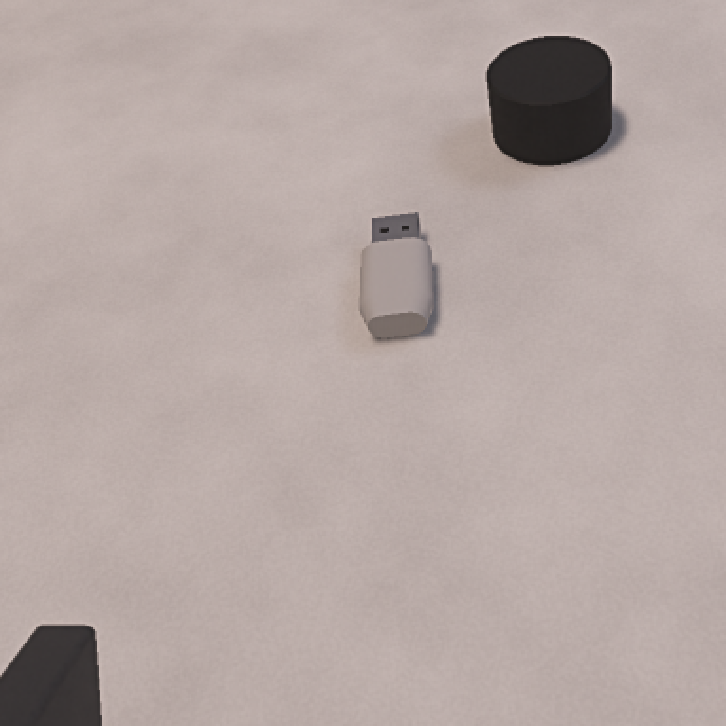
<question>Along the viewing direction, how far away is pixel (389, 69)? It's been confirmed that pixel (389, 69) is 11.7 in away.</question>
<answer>11.7 in.</answer>
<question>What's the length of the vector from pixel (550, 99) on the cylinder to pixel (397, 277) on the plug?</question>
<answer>About 2.5 in.</answer>
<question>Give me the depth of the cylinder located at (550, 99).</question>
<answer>About 9.3 in.</answer>
